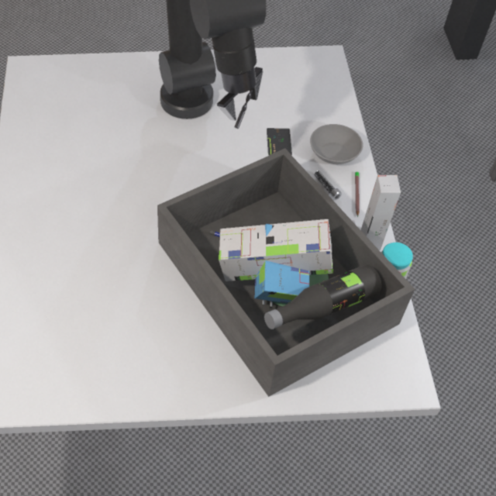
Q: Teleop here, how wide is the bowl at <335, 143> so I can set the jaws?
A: about 0.4 ft
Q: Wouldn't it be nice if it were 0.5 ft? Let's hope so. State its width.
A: about 0.4 ft
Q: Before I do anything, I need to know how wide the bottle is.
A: about 0.2 ft
